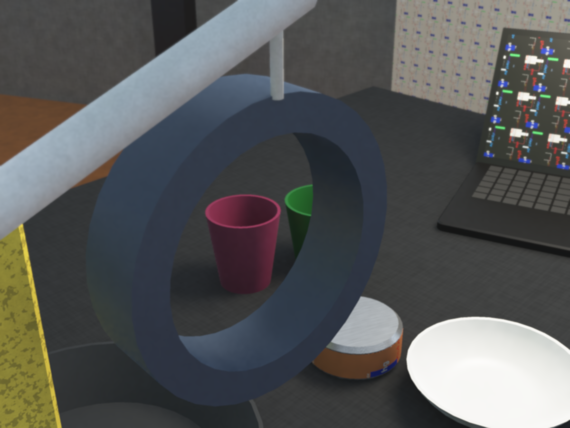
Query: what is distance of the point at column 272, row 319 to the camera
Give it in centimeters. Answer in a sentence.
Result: The point at column 272, row 319 is at a depth of 24.9 cm.
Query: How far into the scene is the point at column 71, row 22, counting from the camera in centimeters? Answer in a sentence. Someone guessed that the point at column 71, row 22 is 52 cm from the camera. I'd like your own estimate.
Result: Seen from the camera, the point at column 71, row 22 lies at a depth of 409.4 cm.
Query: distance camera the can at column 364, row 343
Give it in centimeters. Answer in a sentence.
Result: The can at column 364, row 343 has a depth from the camera of 60.4 cm.
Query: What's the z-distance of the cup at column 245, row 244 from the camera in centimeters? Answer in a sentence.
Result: Along the camera's viewing axis, the cup at column 245, row 244 is 70.1 cm out.
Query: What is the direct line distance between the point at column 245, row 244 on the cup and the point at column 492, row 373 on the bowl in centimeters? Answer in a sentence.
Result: Measured point to point, the point at column 245, row 244 on the cup and the point at column 492, row 373 on the bowl are 25.5 cm apart.
